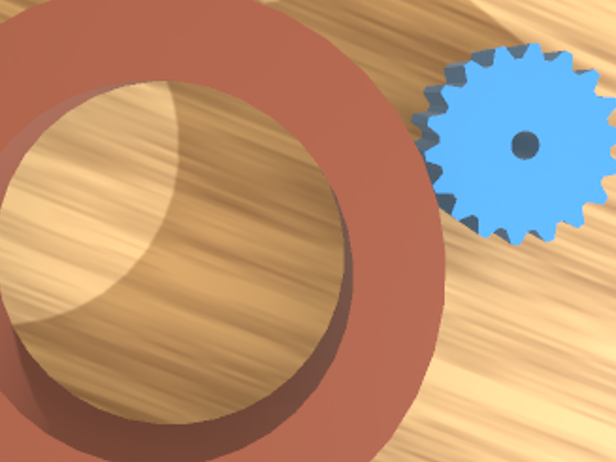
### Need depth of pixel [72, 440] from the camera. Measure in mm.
189 millimetres.

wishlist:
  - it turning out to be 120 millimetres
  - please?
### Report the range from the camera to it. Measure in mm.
189 millimetres.

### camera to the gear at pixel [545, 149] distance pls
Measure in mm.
182 millimetres.

